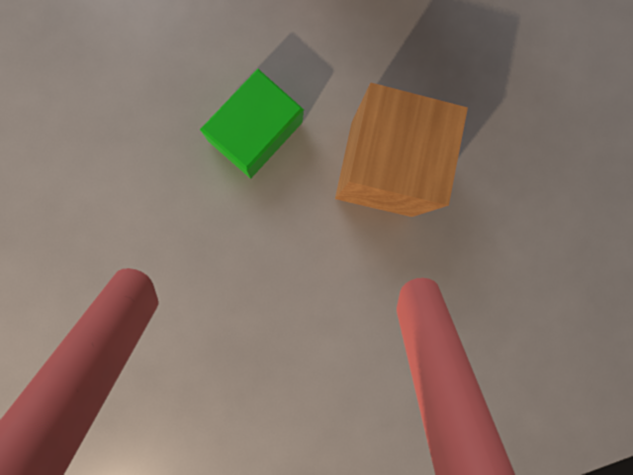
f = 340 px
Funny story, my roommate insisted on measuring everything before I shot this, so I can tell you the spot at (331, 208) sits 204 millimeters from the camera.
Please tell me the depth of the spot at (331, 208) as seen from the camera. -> That's 204 millimeters.
